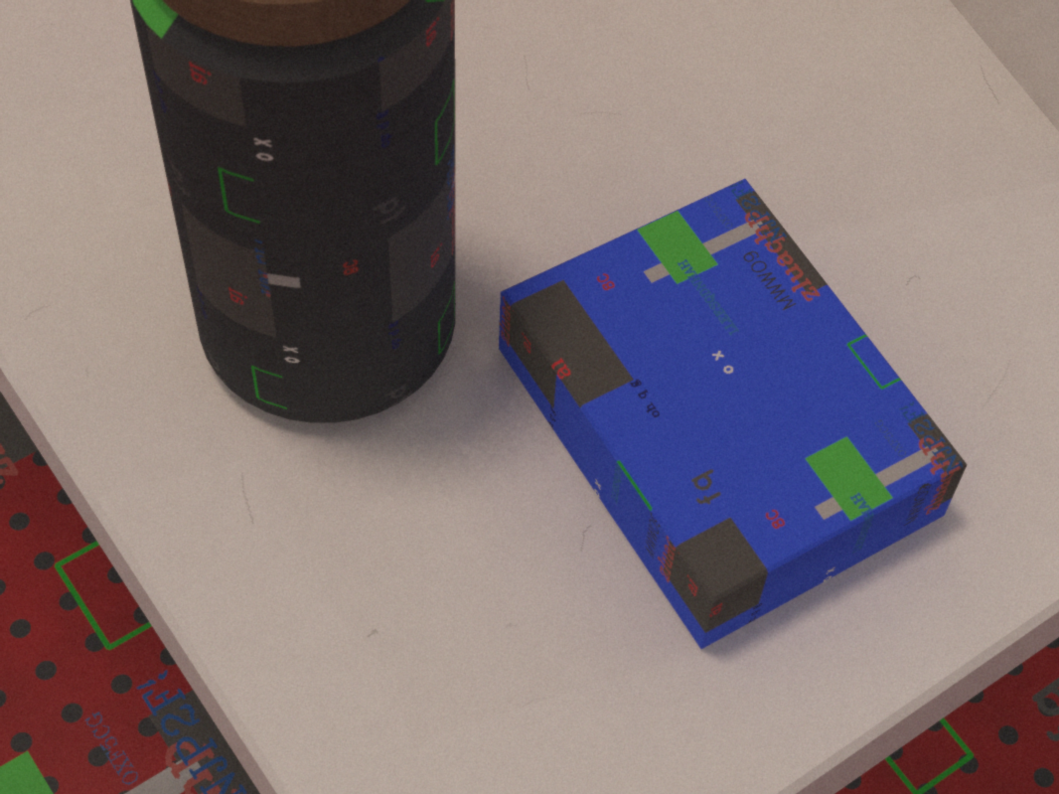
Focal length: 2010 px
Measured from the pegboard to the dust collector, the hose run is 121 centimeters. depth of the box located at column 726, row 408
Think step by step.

True size ≈ 7.3 cm
Edge pixels: (594, 489), (851, 316)
Apparent size = sqrt((851 - 594)^2 + (489 - 316)^2) = 310 px
Distance = focal length * true size / apparent size = 2010 * 7.3 / 310 = 47.3 cm
